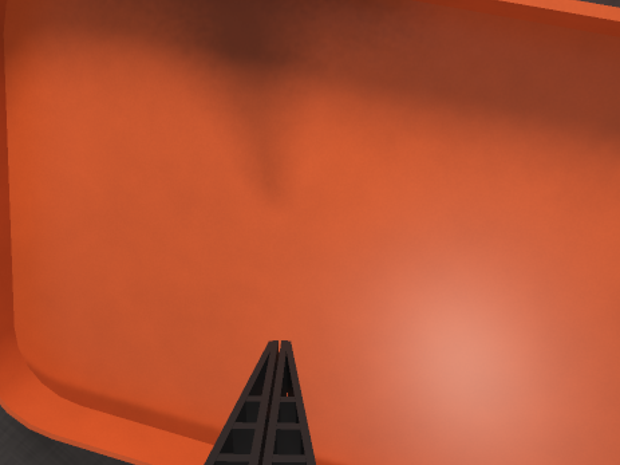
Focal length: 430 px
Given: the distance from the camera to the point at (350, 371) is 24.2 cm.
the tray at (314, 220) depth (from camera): 21.9 cm
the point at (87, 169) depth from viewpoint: 23.1 cm
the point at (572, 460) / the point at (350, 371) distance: 12.8 cm
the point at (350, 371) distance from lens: 24.2 cm
